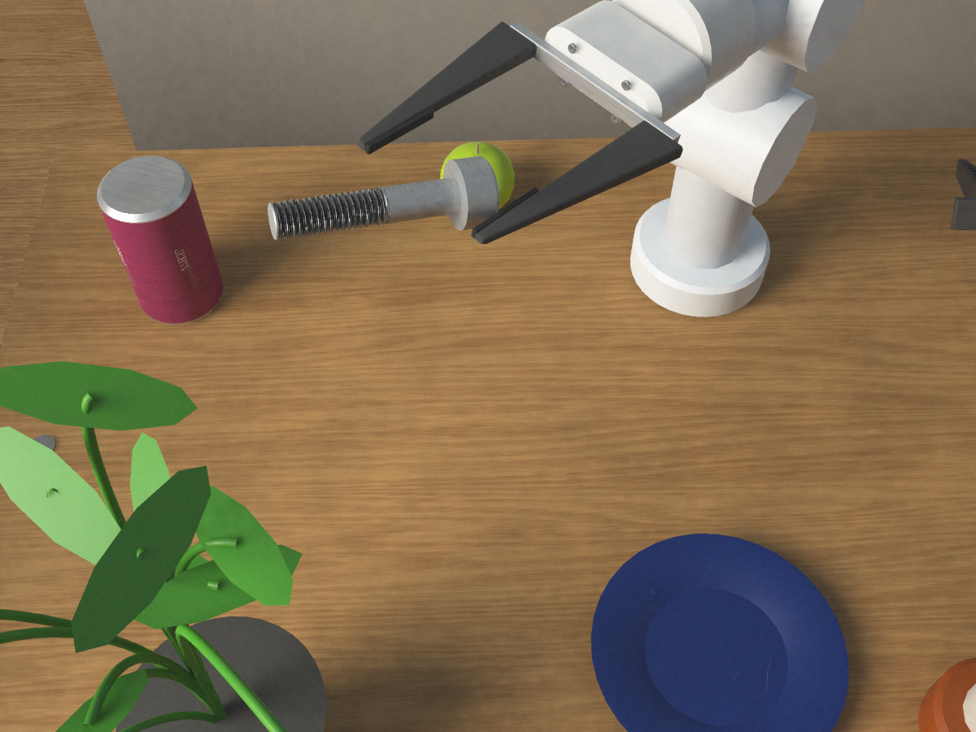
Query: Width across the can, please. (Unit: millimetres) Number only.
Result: 64
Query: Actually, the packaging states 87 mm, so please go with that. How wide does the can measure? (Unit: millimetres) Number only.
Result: 87
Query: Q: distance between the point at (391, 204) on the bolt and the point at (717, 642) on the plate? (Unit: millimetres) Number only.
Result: 529
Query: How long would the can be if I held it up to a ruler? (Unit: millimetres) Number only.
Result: 177
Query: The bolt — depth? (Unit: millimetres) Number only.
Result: 608
